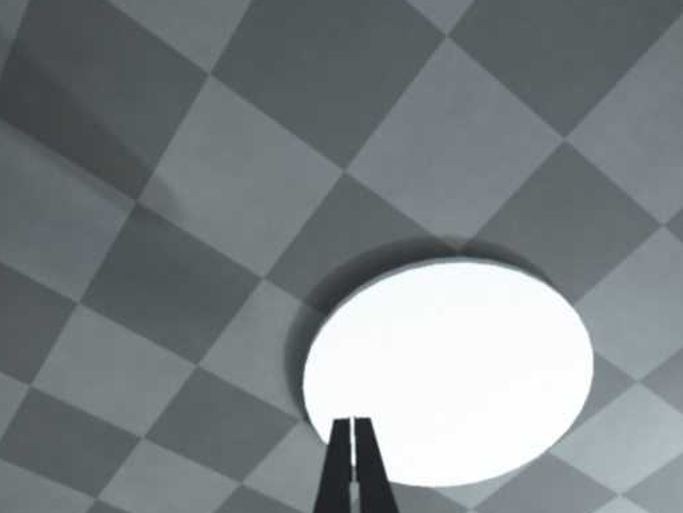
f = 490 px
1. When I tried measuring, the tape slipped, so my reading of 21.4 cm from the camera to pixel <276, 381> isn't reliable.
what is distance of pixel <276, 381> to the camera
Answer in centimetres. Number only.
17.8
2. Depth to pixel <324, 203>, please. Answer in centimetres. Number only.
14.7
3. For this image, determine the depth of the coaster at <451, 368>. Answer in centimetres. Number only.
16.9
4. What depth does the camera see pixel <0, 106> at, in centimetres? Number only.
13.5
